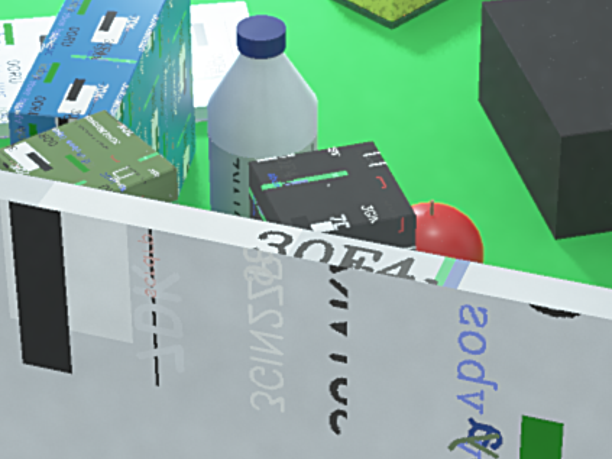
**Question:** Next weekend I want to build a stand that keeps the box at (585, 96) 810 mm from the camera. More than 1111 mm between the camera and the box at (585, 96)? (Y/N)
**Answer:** Y

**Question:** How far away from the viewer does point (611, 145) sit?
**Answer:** 1609 mm

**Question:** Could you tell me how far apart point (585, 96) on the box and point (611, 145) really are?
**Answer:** 43 mm

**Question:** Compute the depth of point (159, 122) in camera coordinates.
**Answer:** 1603 mm

